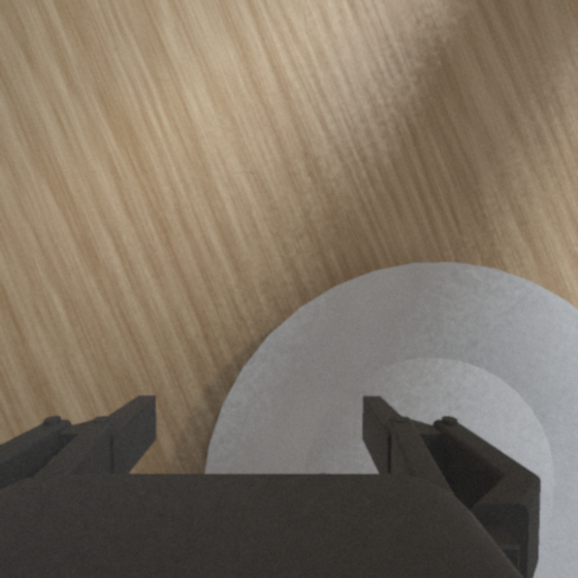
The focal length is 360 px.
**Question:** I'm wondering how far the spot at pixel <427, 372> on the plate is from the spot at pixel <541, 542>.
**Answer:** About 0.111 m

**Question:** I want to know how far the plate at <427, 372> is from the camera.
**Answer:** About 0.19 m

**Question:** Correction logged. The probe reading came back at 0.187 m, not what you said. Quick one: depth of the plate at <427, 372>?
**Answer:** 0.187 m

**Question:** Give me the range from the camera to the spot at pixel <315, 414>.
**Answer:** About 0.184 m

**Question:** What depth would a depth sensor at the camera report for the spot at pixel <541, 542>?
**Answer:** About 0.189 m

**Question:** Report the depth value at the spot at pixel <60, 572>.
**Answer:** About 0.039 m

